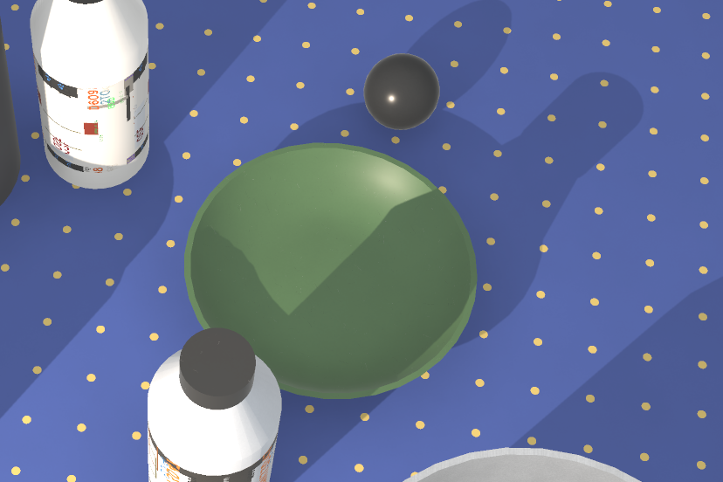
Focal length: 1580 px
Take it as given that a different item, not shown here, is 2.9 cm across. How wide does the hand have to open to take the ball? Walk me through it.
Distance from the camera ≈ 79.4 cm
Opposite edges: (368, 108), (435, 74)
Size in pixels = √((435 - 368)² + (108 - 74)²) = 75 px
Physical size = distance from the camera × size in pixels / focal length = 79.4 × 75 / 1580 = 3.8 cm
